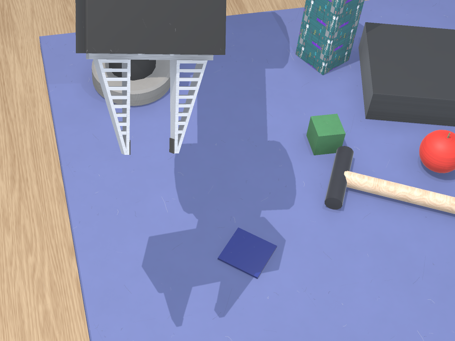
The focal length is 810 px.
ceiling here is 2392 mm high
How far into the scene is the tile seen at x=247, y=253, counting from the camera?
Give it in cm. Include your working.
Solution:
Actual size ≈ 6.2 cm
Opposite edges: (228, 243), (266, 262)
Size in pixels = √((266 − 228)² + (262 − 243)²) = 42 px
Depth = focal length × actual size ÷ size in pixels = 810 × 6.2 ÷ 42 = 119.6 cm
